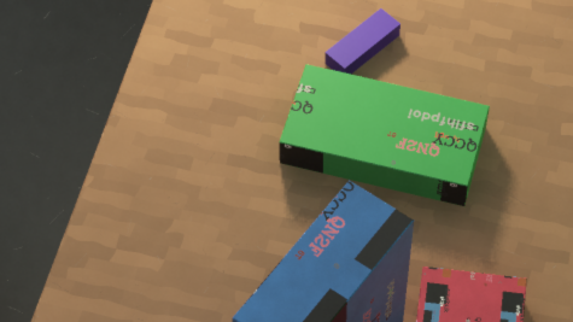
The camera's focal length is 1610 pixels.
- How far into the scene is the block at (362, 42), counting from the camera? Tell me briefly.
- About 5.2 ft.
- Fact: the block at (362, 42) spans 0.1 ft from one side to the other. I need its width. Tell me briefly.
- 0.1 ft wide.
